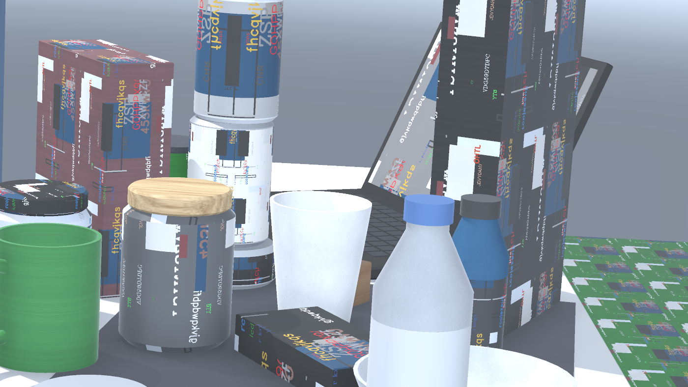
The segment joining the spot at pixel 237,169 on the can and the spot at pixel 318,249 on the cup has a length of 0.15 metres.
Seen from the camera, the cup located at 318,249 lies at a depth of 1.39 metres.
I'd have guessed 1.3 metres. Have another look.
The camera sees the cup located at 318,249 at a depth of 1.39 metres.
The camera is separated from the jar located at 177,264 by 1.31 metres.
